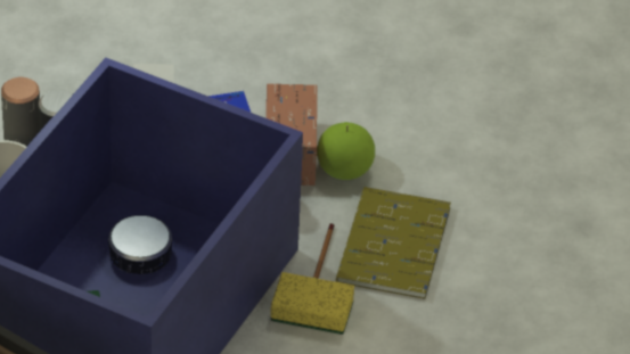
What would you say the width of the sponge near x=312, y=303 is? Around 0.07 m
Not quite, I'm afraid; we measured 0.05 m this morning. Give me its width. 0.05 m
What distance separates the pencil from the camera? Around 2.9 m
